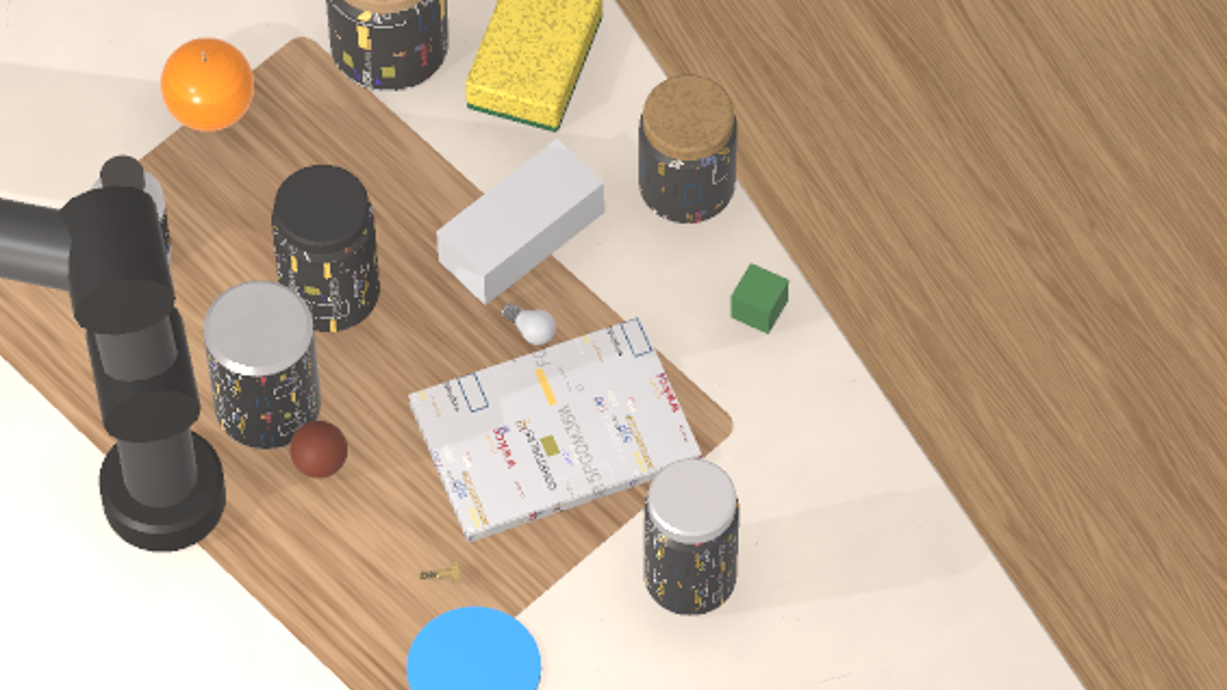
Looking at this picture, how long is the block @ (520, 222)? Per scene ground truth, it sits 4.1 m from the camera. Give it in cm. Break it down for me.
Distance from the camera ≈ 410.0 cm (as stated)
Endpoints: (454, 273), (588, 169)
Size in the image = √((588 - 454)² + (273 - 169)²) = 170 px
Focal length ≈ 5240 px
Actual size = distance from the camera × size in the image / focal length = 410.0 × 170 / 5240 = 13.3 cm
